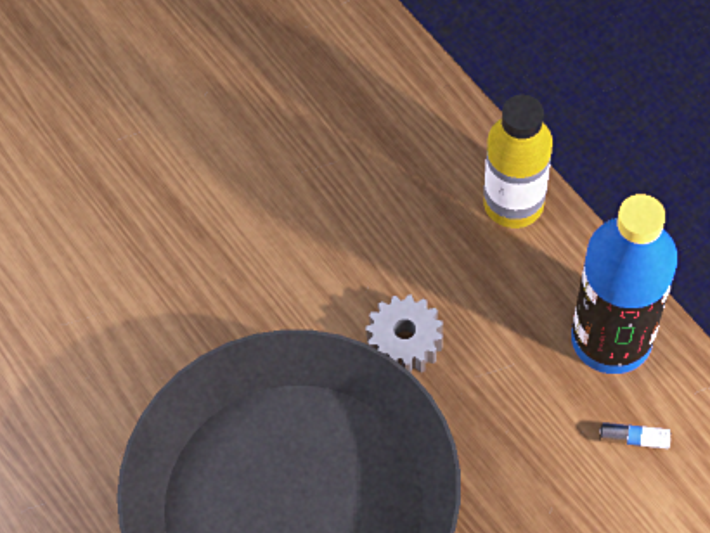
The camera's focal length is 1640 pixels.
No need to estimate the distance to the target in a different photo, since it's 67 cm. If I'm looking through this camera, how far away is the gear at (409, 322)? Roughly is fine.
The gear at (409, 322) sits about 123 cm away.
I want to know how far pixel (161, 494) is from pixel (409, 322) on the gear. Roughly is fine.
Roughly 22 cm in a straight line.
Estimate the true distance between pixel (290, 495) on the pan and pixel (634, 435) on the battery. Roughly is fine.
Just about 25 cm.
